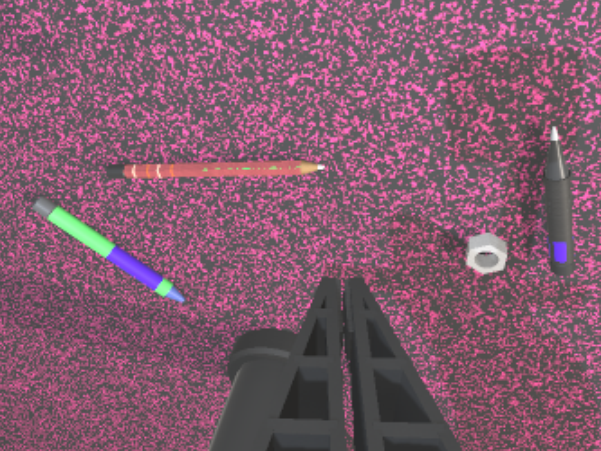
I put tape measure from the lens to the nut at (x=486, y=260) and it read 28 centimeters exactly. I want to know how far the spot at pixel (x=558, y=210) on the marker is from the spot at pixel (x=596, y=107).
5 centimeters

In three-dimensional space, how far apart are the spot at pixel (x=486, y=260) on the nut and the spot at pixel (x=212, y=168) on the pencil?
16 centimeters

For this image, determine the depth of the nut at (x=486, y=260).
28 centimeters from the camera.

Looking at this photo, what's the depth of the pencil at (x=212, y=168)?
Depth: 28.1 centimeters.

